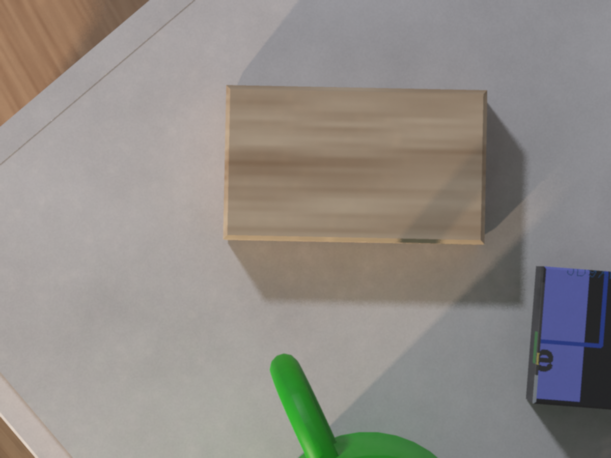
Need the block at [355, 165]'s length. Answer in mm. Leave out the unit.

91

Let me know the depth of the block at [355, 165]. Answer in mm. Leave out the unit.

882

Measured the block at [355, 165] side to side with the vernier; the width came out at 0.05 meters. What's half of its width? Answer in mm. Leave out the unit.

25

